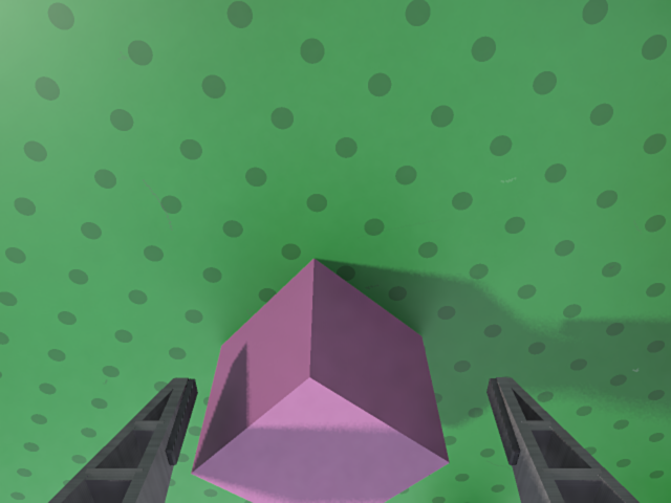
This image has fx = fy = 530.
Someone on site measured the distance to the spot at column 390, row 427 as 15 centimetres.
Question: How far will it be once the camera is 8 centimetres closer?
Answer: Going by the figure you gave, it's 7 centimetres.

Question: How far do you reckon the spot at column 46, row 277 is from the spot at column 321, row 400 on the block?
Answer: Straight line: 11.3 centimetres.

